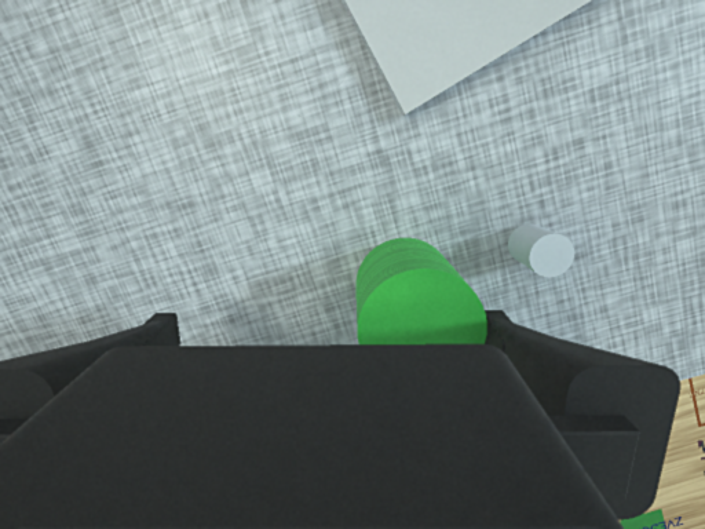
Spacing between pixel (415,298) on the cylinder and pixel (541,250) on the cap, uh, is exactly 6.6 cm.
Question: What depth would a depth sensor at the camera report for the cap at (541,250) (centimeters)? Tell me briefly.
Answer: 18.3 cm.

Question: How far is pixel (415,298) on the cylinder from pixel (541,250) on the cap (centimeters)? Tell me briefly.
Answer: Based on your figure, 6.6 cm.

